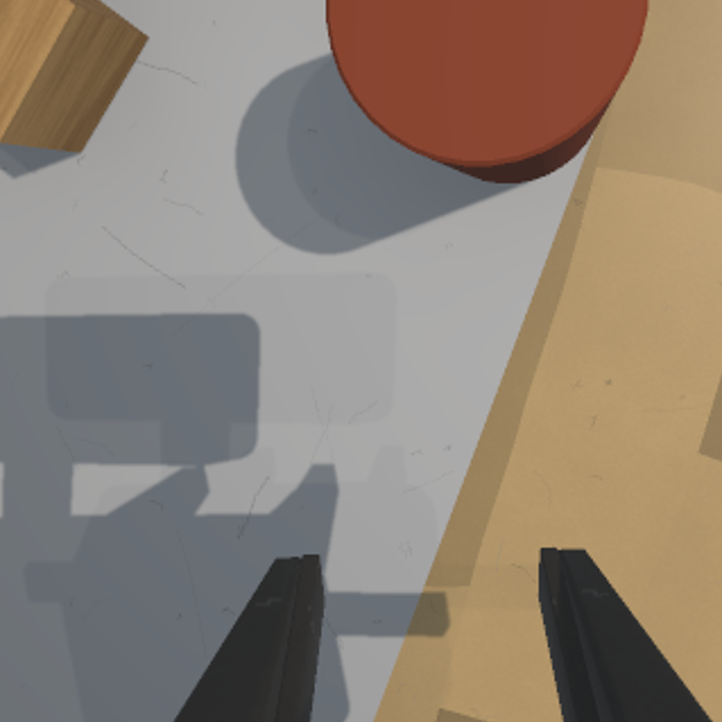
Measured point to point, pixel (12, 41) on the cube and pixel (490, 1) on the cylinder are 10.7 centimeters apart.
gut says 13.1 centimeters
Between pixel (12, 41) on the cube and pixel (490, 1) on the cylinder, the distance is 10.7 centimeters.
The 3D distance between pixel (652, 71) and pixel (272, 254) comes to 9.2 centimeters.
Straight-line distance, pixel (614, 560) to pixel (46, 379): 14.5 centimeters.
